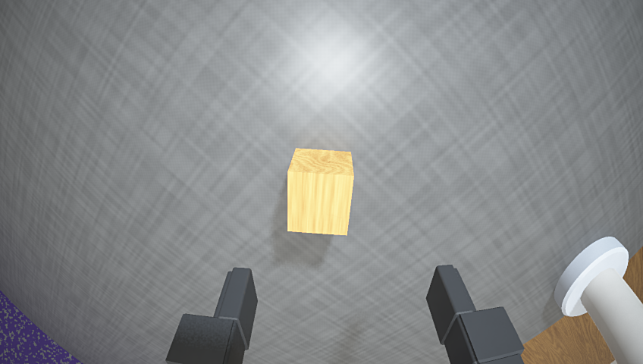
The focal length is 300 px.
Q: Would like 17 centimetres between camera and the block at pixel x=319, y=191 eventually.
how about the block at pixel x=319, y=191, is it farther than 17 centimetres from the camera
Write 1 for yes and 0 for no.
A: 0
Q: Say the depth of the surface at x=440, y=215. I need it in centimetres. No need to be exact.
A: about 18 centimetres
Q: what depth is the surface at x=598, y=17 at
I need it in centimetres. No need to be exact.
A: about 11 centimetres
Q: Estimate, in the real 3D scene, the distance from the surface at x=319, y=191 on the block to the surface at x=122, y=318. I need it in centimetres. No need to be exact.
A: about 29 centimetres
